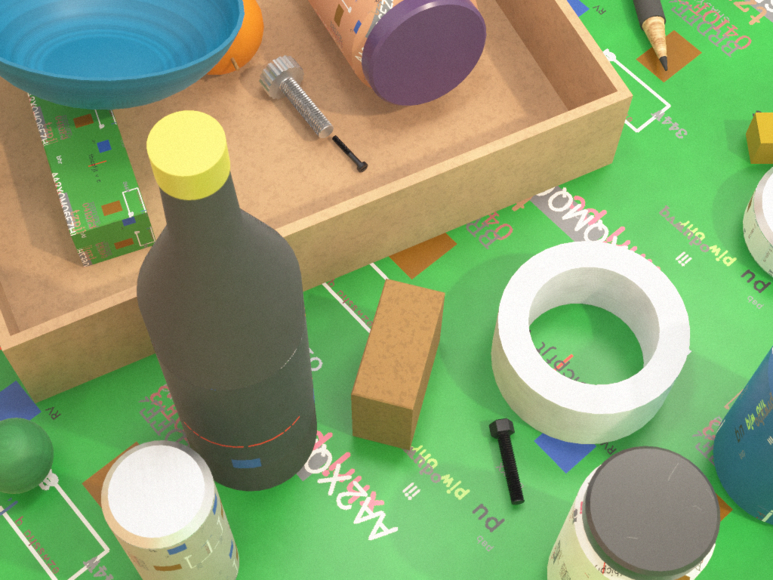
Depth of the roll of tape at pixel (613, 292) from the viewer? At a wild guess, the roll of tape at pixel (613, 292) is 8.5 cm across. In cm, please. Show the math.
True size ~ 10.9 cm
Edges: (501, 299), (673, 385)
Size in the image = sqrt((673 - 501)**2 + (385 - 299)**2) = 192 px
Focal length ~ 1250 px
Depth = focal length * true size / size in the image = 1250 * 10.9 / 192 = 71.0 cm
